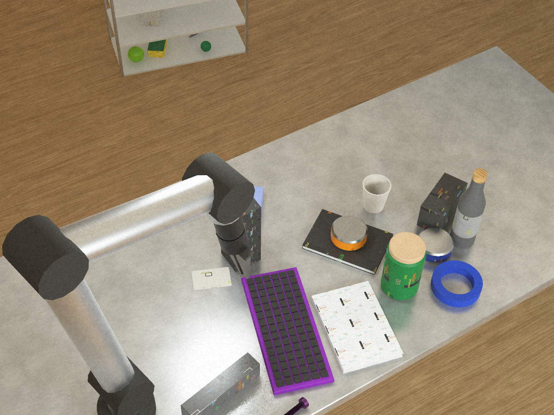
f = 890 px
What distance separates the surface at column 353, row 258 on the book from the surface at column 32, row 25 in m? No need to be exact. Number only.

2.2

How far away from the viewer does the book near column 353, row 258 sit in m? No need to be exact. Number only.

2.1

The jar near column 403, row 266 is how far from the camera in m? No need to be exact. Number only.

1.9

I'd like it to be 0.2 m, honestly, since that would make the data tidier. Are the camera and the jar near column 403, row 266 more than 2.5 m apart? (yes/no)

No.

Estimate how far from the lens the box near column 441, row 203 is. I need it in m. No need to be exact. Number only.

2.1

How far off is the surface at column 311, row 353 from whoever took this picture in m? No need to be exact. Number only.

1.9

